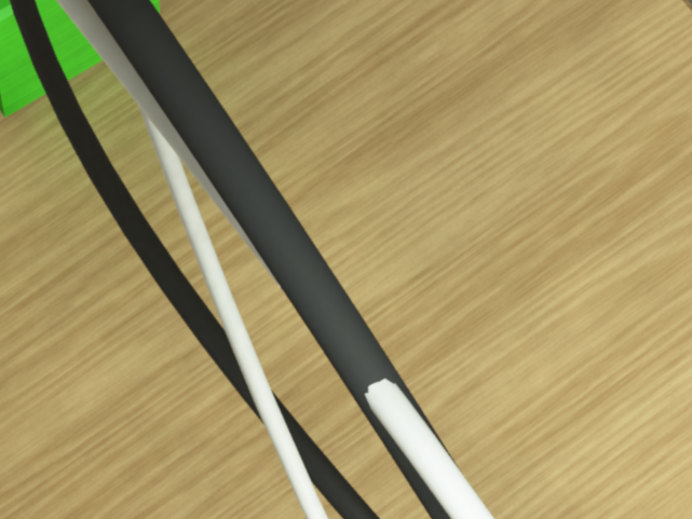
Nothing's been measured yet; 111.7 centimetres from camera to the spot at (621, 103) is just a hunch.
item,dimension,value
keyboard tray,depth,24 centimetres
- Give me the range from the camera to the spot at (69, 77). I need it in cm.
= 92.9
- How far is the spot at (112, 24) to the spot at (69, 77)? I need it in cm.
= 30.9
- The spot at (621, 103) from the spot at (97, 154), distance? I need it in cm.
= 21
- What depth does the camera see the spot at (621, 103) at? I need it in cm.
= 93.8
